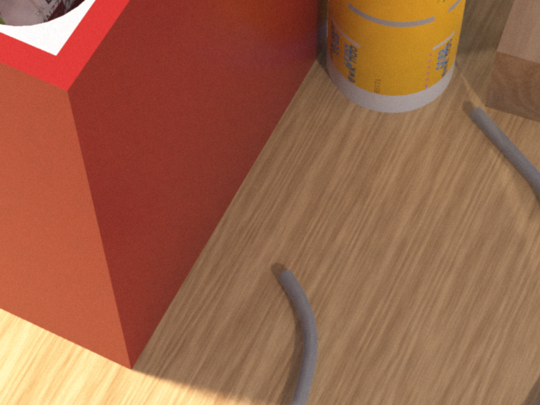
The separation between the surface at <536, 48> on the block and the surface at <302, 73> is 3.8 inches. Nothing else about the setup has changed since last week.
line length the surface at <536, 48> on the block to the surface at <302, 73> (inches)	3.8
